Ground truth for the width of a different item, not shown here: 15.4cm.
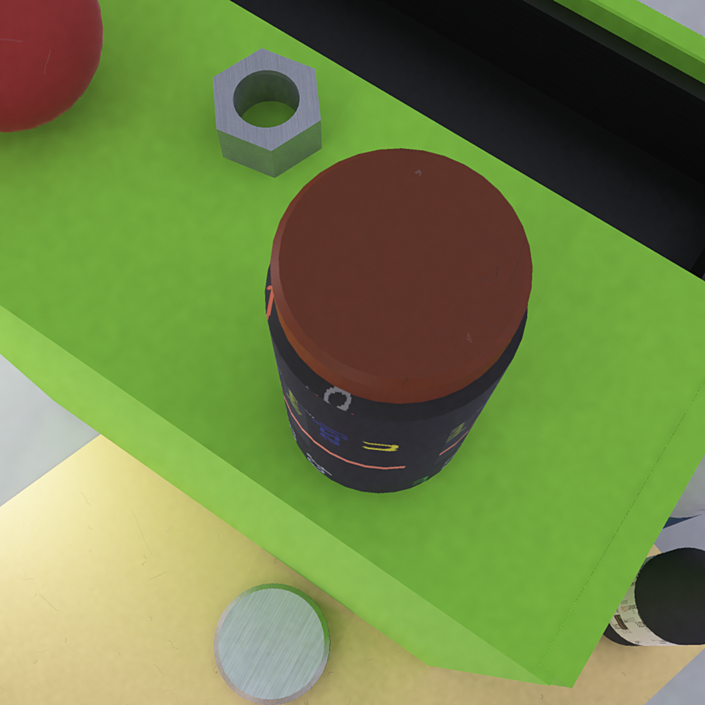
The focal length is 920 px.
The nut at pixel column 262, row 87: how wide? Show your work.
Distance from the camera: about 33.8 cm
Opposite edges: (216, 118), (319, 107)
Span in the image = sqrt((319 - 216)^2 + (118 - 107)^2) = 104 px
Actual span = distance from the camera * span in the image / focal length = 33.8 * 104 / 920 = 3.8 cm
